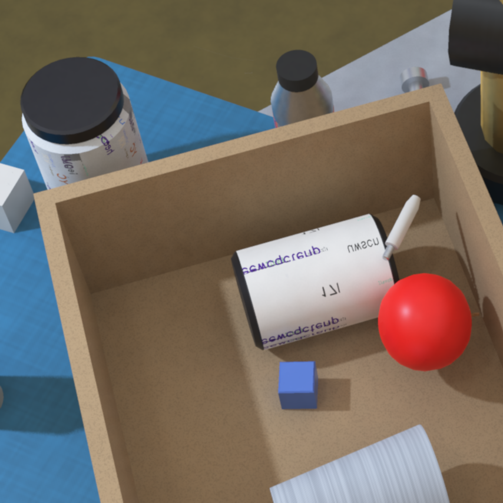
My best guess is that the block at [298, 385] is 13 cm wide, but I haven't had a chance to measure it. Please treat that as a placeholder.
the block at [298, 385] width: 3 cm
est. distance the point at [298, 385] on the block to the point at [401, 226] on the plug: 13 cm
